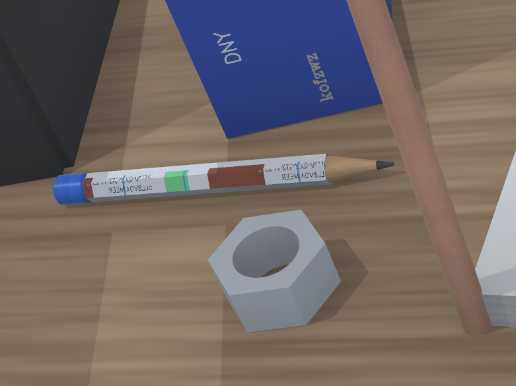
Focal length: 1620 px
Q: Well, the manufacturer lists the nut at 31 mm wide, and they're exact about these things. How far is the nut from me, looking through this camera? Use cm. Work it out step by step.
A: Actual size = 3.1 cm (from the question)
Edge pixels: (225, 296), (326, 245)
Size in the image = √((326 − 225)² + (296 − 245)²) = 113 px
Depth = focal length × actual size ÷ size in the image = 1620 × 3.1 ÷ 113 = 44.4 cm
